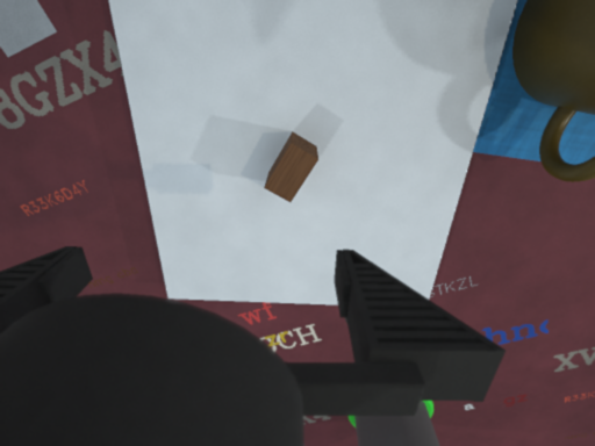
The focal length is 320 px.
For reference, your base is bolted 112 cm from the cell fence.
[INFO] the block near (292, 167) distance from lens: 18 cm
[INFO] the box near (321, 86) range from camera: 19 cm
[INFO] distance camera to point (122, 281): 28 cm
